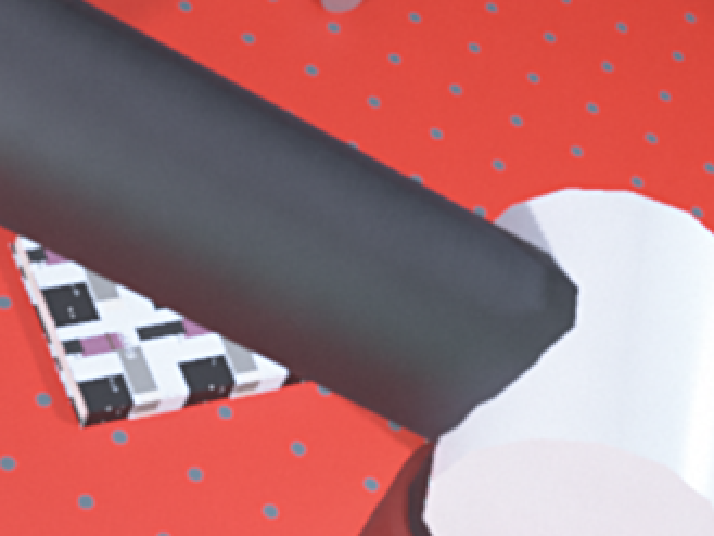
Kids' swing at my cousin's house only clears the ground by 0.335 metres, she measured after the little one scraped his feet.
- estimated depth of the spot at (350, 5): 1.285 metres
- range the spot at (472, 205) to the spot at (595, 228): 0.672 metres
